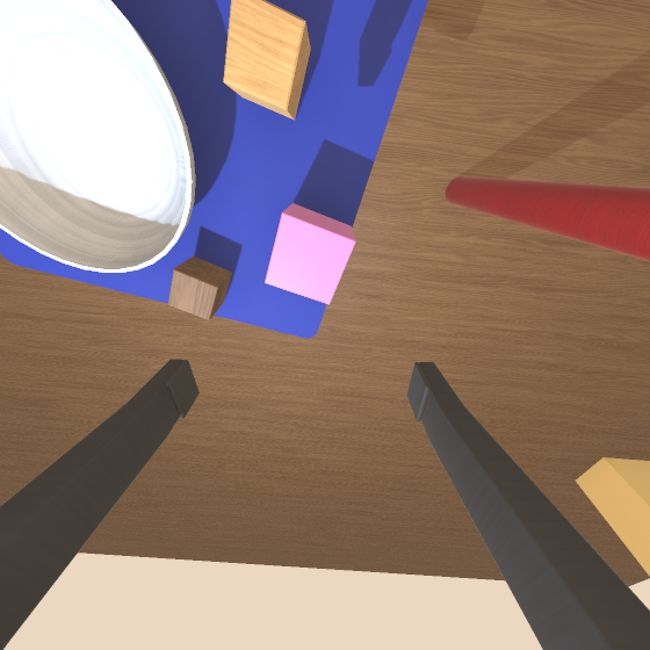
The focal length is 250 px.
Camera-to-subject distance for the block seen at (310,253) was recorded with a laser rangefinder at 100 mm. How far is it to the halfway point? 50 mm
